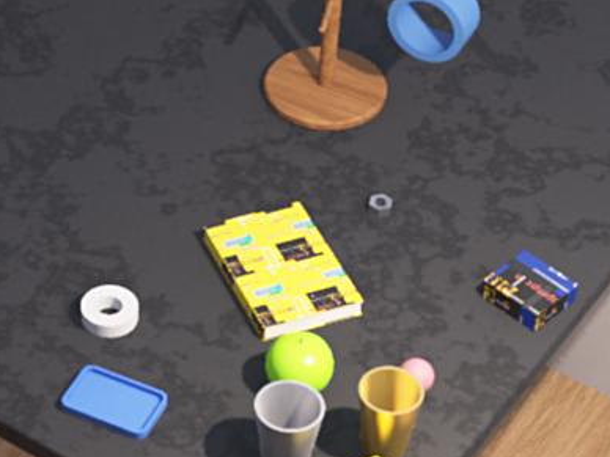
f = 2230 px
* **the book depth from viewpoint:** 2.63 meters
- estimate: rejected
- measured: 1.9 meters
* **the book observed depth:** 1.9 meters
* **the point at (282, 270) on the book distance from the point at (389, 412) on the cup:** 0.22 meters
